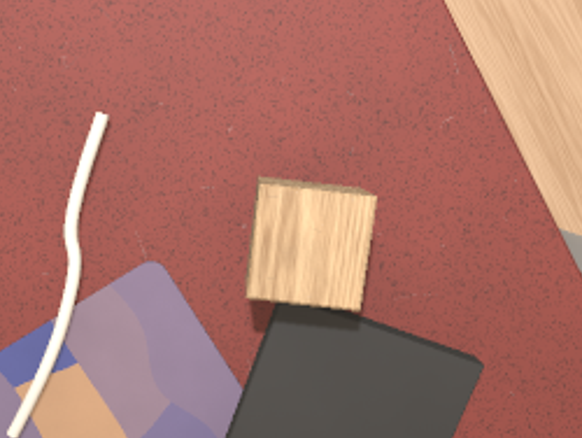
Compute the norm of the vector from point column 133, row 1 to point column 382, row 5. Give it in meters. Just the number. 0.13
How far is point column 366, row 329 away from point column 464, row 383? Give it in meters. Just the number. 0.06
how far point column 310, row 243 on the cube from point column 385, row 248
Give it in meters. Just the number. 0.07
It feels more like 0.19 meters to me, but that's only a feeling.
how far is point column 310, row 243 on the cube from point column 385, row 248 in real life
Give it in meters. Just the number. 0.07
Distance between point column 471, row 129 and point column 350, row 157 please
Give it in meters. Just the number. 0.06
